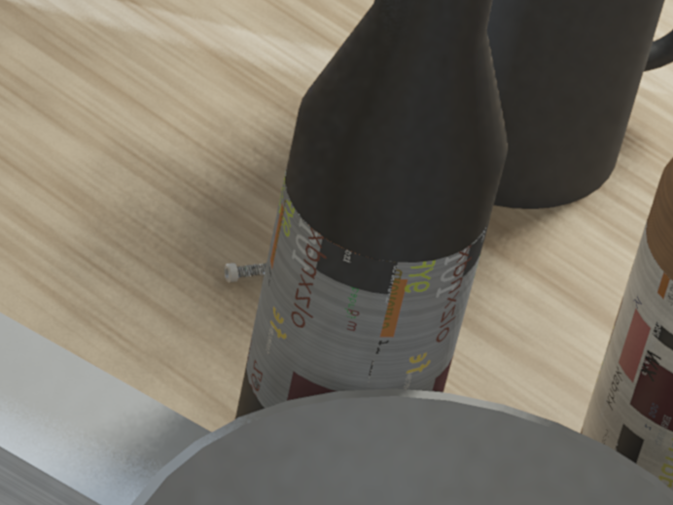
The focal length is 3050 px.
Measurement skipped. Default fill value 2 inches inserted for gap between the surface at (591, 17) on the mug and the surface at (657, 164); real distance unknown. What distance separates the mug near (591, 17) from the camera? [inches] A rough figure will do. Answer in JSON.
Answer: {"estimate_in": 39}
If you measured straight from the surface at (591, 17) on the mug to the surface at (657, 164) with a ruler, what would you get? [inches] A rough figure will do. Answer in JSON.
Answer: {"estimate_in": 4}
